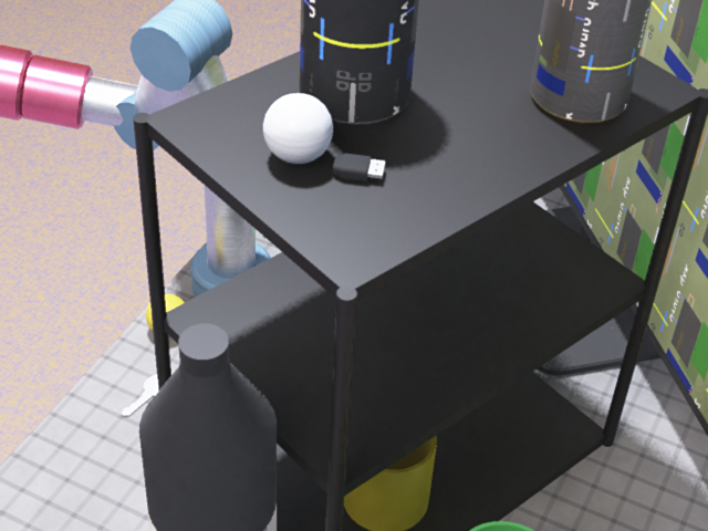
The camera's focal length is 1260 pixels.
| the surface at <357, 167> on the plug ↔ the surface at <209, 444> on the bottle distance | 7.6 inches |
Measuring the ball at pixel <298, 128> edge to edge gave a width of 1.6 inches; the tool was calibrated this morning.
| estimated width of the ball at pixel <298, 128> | 1.6 inches |
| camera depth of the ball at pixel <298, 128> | 29.1 inches |
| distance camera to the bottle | 29.7 inches |
